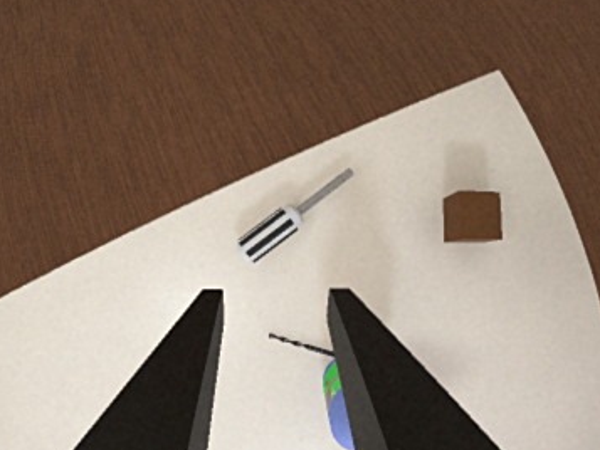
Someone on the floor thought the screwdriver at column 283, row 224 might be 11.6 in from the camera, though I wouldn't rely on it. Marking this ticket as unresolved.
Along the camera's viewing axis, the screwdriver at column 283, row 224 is 14.1 in out.
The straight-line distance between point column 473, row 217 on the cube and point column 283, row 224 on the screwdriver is 7.2 in.
